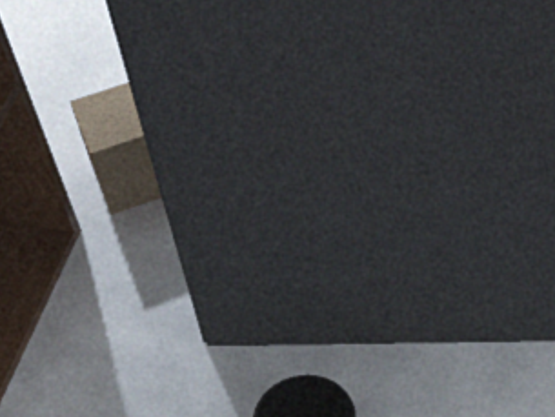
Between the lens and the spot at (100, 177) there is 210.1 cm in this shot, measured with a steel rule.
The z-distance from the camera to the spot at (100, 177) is 210.1 cm.
